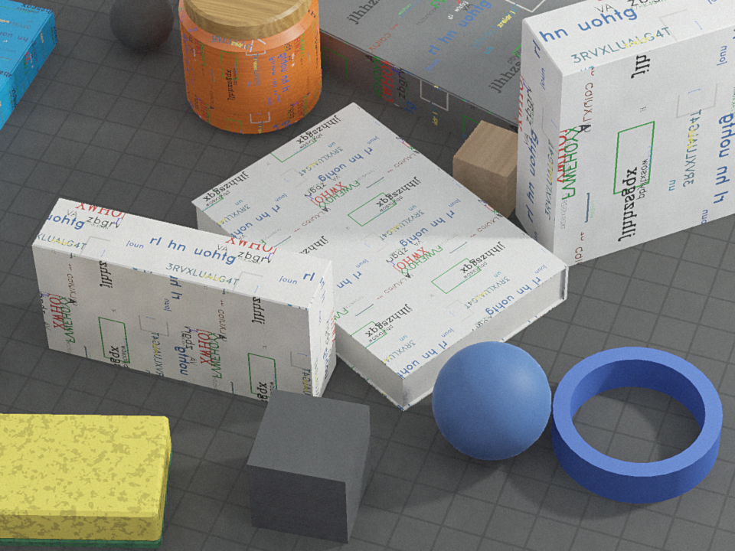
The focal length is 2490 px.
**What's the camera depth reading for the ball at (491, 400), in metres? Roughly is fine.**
Maybe 1.4 m.

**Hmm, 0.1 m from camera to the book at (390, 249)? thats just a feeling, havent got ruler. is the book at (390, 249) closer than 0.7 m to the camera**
No

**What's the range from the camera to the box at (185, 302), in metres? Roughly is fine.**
It's roughly 1.4 m from the lens.

